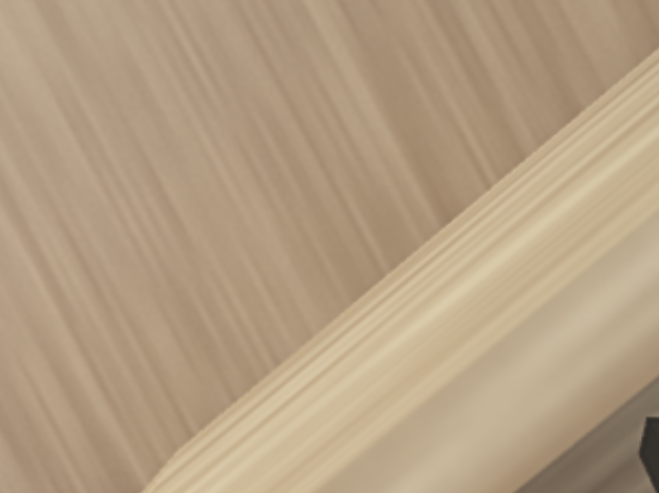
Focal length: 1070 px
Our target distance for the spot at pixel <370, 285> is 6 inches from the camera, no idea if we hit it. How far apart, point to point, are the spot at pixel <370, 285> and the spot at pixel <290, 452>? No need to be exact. ~2 inches
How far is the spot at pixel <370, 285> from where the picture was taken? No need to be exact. ~5 inches
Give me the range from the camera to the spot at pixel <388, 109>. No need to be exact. ~5 inches
